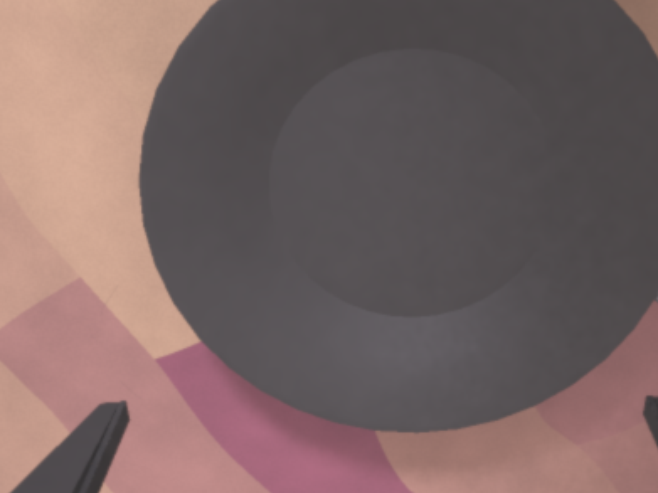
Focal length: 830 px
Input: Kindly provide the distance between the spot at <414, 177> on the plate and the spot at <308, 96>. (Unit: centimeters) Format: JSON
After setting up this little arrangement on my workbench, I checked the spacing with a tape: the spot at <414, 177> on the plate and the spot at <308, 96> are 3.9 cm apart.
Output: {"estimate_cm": 3.9}
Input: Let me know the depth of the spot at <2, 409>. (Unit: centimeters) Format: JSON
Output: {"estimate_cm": 30.3}
